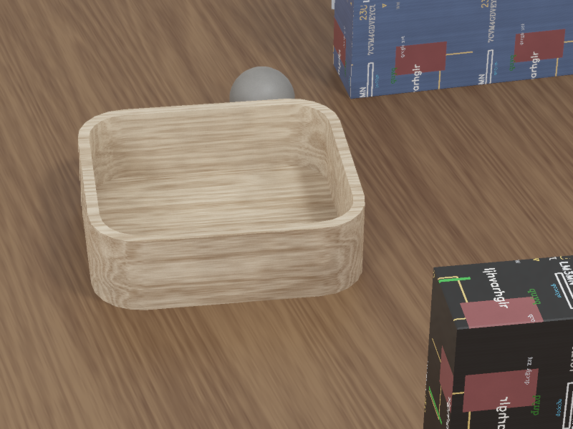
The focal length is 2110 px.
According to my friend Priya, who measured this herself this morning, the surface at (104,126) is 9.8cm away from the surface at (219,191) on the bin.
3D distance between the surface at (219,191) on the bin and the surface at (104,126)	9.8cm
